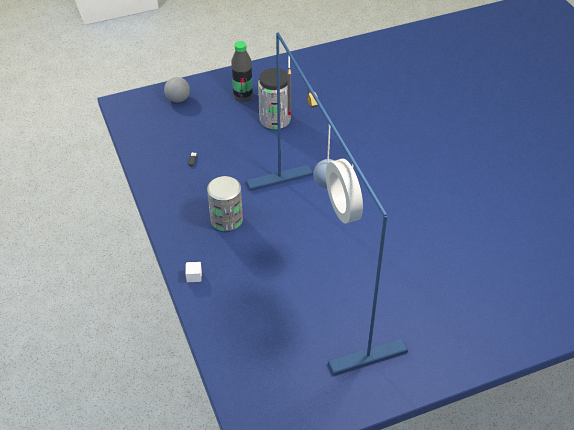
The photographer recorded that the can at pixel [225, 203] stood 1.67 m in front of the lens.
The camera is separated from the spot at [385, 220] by 1.24 m.
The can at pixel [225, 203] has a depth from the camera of 1.67 m.
